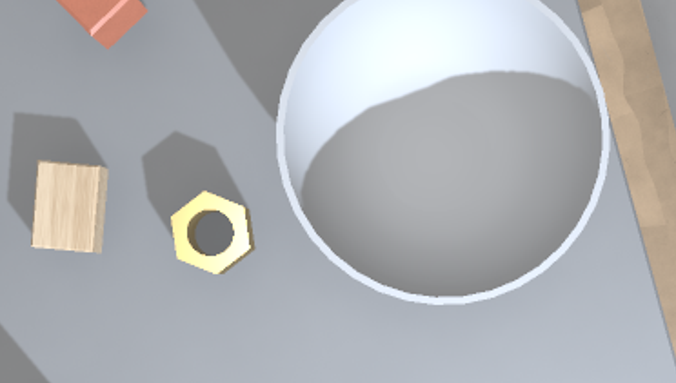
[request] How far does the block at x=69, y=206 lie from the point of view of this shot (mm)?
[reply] 376 mm
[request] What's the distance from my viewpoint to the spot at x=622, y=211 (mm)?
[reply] 380 mm
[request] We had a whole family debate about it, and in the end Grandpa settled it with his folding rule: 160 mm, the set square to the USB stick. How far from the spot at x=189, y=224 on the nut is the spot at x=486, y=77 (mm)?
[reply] 148 mm
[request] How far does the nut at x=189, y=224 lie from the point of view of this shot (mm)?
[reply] 373 mm
